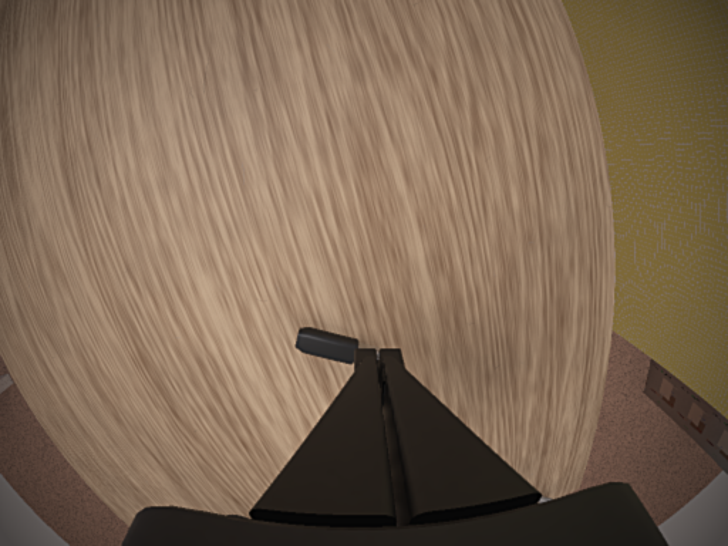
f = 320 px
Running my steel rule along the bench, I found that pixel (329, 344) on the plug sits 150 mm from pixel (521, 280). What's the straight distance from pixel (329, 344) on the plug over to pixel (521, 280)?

150 mm

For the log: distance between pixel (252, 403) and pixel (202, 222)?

154 mm

